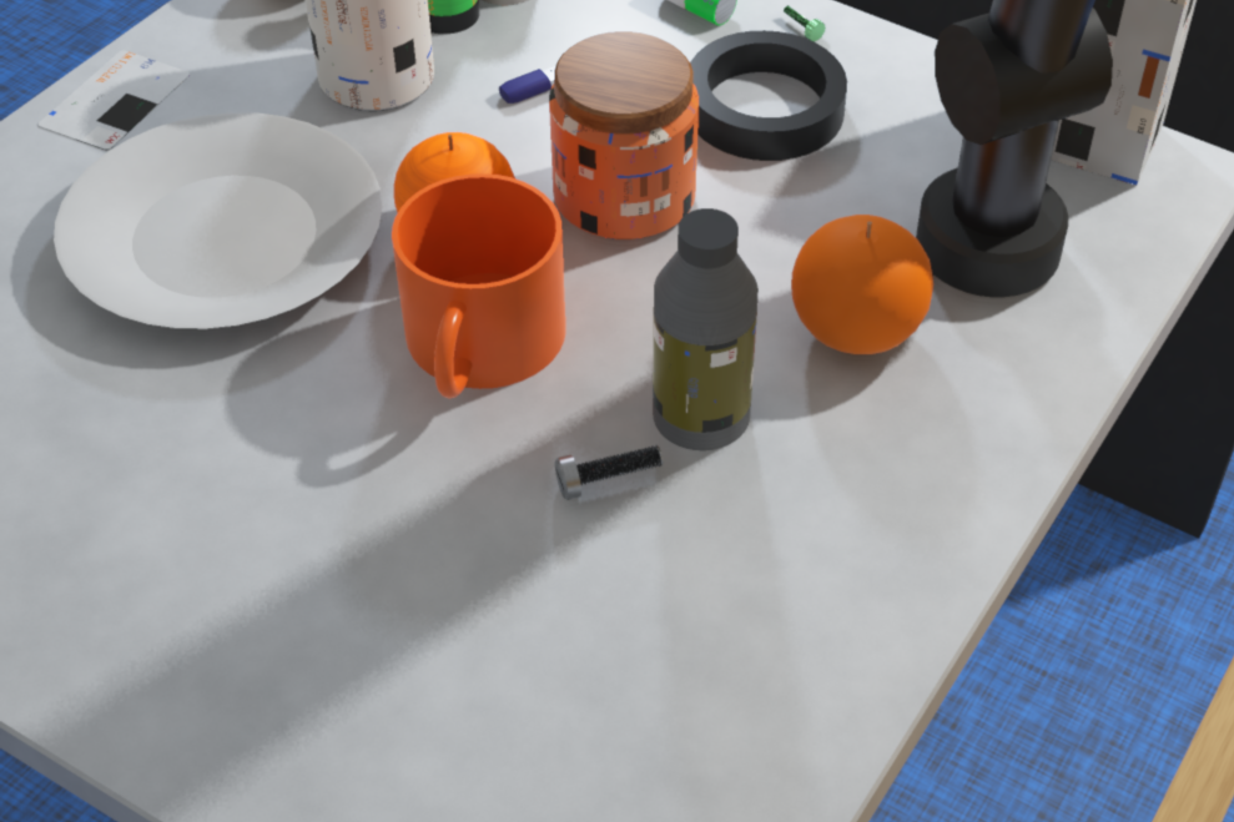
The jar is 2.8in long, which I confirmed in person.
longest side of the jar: 2.8in
